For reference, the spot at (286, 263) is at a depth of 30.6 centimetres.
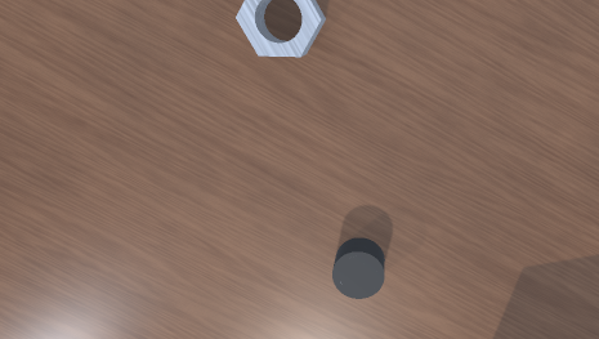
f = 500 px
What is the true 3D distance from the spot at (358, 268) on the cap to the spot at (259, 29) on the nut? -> 13.8 centimetres
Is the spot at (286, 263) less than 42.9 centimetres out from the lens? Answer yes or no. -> yes
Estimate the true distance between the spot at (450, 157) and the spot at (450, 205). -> Straight line: 2.8 centimetres.
